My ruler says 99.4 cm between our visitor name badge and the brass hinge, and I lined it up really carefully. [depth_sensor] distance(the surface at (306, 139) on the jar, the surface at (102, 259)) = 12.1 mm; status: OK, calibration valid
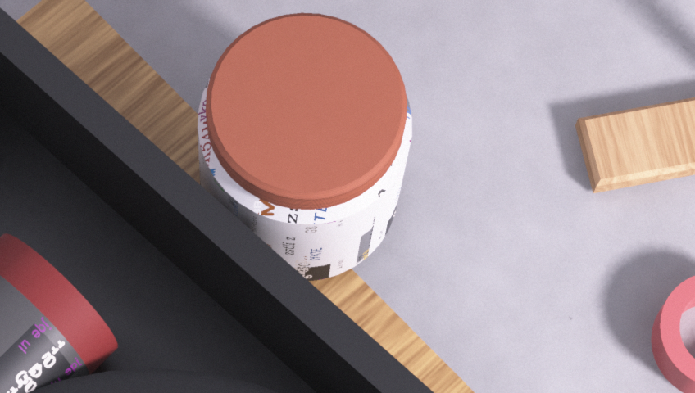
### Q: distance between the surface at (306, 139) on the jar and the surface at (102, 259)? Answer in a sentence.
About 12.1 cm, going by the photo. Is 12.1 mm a typo?

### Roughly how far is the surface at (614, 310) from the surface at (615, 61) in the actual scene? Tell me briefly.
About 10.8 cm apart.

